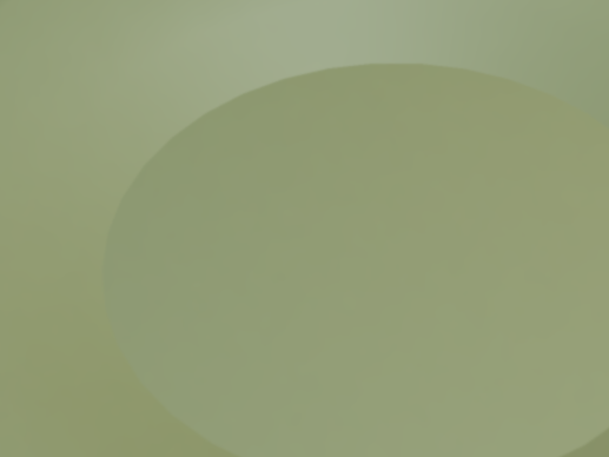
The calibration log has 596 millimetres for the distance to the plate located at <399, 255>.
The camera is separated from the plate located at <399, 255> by 596 millimetres.
